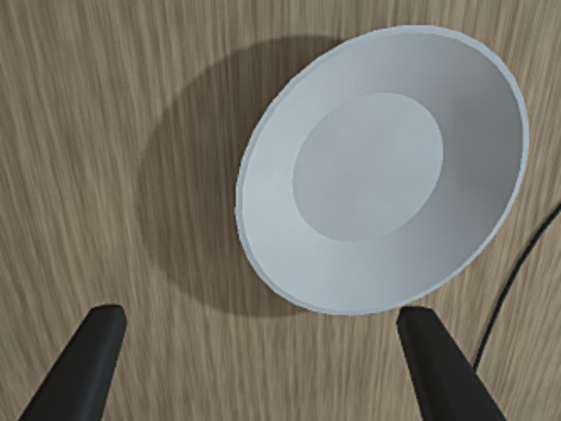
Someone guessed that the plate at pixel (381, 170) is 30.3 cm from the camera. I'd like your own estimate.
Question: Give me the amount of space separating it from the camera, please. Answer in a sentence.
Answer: The distance between the lens and the plate at pixel (381, 170) is 22.9 cm.

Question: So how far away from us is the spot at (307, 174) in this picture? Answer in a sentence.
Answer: The scene depth at the spot at (307, 174) is 21.8 cm.

